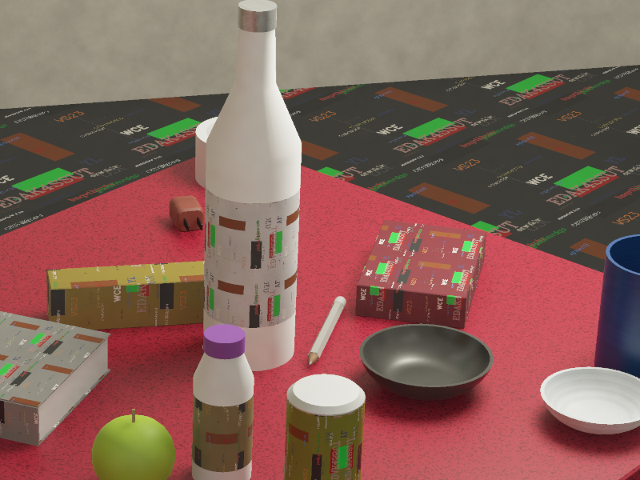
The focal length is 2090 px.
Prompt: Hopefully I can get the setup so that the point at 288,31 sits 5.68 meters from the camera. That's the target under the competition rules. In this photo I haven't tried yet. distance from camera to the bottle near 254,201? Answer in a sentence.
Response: The camera is 1.65 meters from the bottle near 254,201.

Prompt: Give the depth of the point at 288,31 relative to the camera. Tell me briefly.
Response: 4.31 meters.

